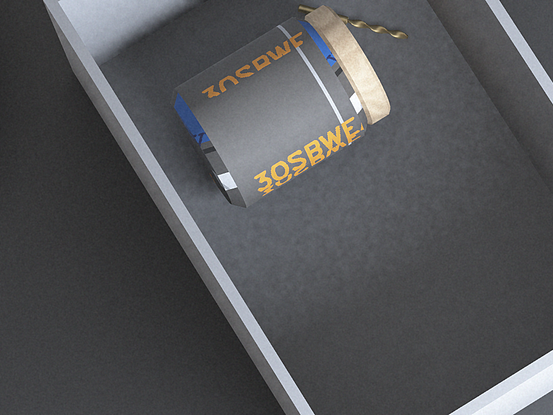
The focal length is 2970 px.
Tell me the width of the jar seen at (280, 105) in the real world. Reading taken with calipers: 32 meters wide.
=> About 0.11 meters, going by the photo. Is 32 meters a typo?
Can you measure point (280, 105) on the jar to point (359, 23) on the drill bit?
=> 0.11 meters.
